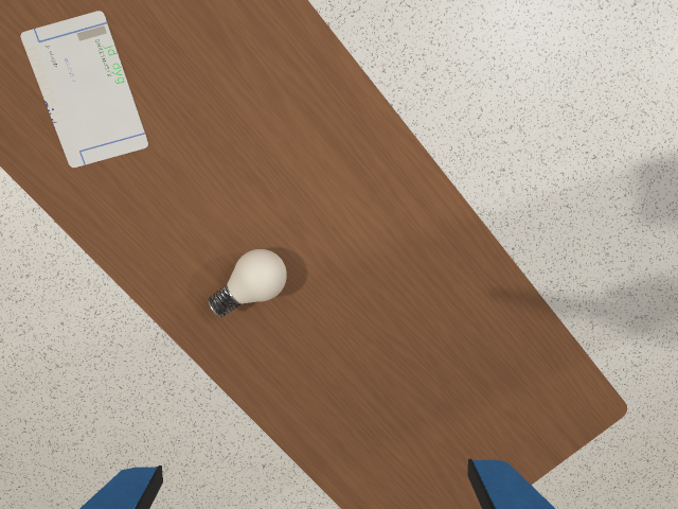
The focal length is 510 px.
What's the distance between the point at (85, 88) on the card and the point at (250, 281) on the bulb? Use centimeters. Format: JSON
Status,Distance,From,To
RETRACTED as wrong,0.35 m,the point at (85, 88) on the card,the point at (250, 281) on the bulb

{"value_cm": 16.2}

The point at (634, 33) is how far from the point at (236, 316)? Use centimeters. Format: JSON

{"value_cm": 32.6}

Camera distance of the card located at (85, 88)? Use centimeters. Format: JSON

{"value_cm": 32.3}

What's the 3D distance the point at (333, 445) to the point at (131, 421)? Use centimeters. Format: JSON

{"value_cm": 15}

